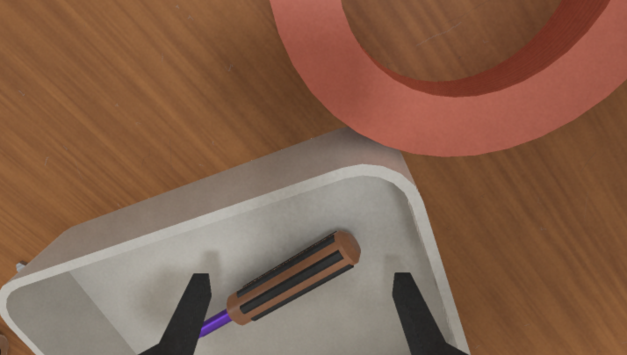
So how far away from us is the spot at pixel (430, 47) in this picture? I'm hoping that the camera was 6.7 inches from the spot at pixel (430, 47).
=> ~5.4 inches
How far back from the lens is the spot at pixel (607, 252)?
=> ~6.7 inches
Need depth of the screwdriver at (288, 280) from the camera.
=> ~6.3 inches
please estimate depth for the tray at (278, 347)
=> ~7.9 inches
